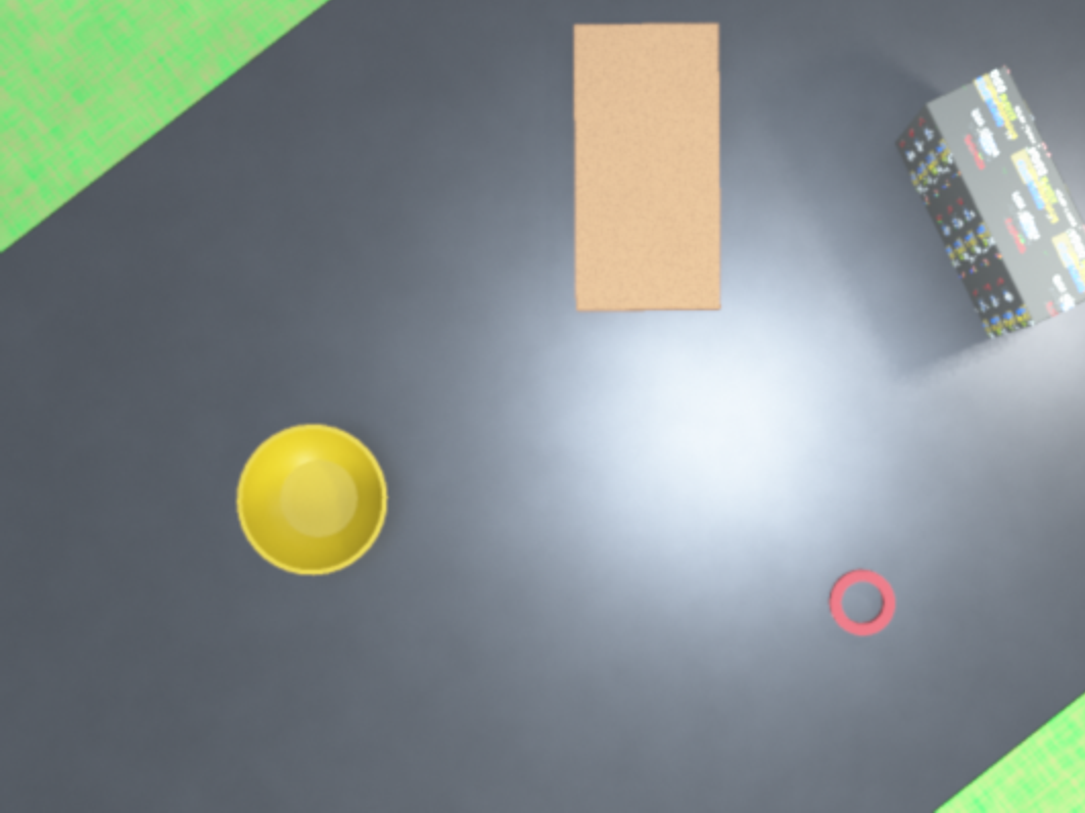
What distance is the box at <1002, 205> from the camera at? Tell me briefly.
The box at <1002, 205> is at a depth of 158 centimeters.

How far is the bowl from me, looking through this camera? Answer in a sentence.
In camera coordinates, the bowl has a depth of 178 centimeters.

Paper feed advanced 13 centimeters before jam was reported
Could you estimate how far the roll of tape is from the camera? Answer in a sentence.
The roll of tape is at a depth of 176 centimeters.

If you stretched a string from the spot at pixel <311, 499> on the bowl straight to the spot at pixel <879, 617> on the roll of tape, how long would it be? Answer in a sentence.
Going straight from the spot at pixel <311, 499> on the bowl to the spot at pixel <879, 617> on the roll of tape covers 43 centimeters.

